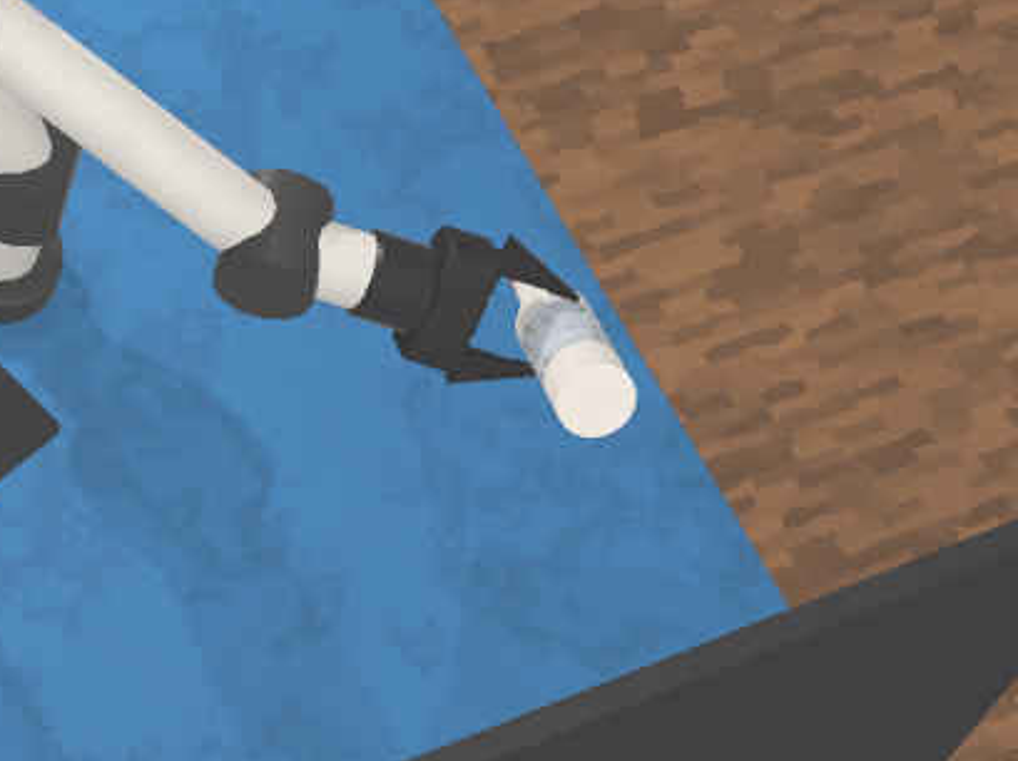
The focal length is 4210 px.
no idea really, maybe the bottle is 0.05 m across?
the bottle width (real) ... 0.06 m
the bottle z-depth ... 3.08 m
